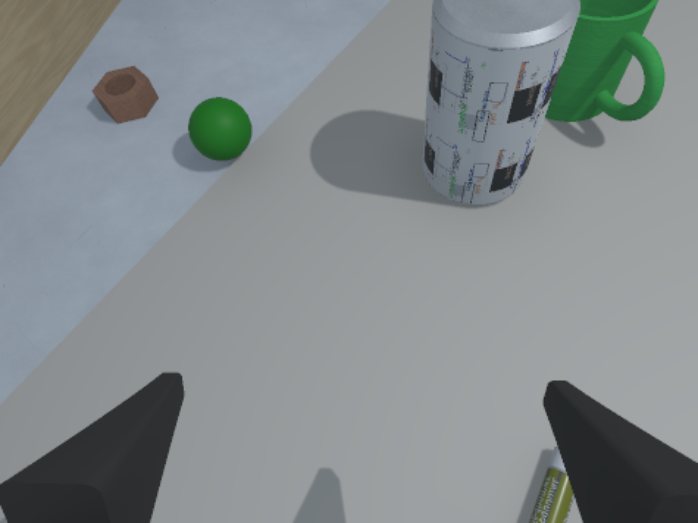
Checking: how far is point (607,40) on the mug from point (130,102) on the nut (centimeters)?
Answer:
32.7 centimetres
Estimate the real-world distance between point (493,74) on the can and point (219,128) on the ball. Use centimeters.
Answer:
17.6 centimetres
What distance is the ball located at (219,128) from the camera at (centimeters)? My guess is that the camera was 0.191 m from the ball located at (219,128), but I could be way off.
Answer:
32 centimetres
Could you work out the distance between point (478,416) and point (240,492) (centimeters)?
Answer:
12.3 centimetres
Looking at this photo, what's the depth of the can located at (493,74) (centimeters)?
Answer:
22.7 centimetres
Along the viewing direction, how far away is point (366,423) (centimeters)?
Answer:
25.6 centimetres
